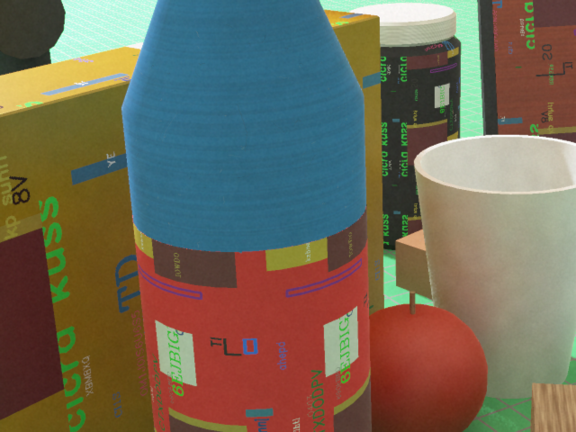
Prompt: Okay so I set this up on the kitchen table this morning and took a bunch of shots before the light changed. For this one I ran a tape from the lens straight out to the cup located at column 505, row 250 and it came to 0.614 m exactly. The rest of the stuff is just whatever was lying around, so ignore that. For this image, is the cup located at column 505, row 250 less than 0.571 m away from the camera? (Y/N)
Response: N.

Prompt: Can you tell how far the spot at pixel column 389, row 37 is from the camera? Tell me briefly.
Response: 0.823 m.

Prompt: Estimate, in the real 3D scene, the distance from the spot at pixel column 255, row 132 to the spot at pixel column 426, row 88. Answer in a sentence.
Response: I get 0.468 m.

